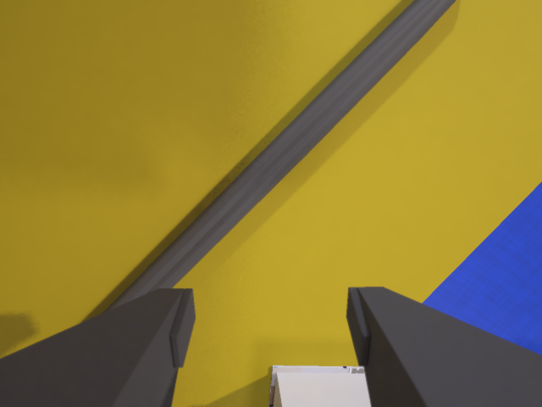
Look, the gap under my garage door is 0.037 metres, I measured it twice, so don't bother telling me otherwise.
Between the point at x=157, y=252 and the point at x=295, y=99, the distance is 0.061 metres.
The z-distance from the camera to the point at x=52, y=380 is 0.055 metres.
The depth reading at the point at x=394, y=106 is 0.12 metres.
